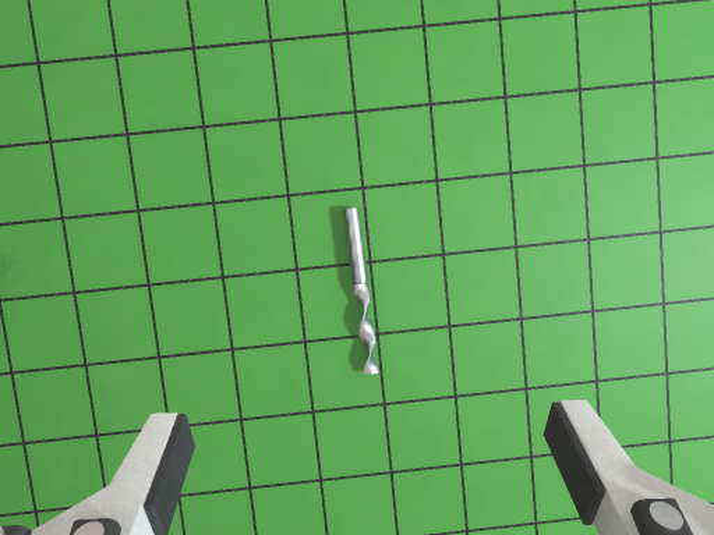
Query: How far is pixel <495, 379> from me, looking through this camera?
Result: 30 cm.
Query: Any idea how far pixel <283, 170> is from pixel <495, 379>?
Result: 18.3 cm.
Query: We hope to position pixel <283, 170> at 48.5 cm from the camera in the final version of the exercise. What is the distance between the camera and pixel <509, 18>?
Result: 28.1 cm.
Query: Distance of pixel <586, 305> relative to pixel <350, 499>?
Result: 19.1 cm.
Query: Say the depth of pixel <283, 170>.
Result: 28.5 cm.
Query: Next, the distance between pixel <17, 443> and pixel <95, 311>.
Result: 9.7 cm.
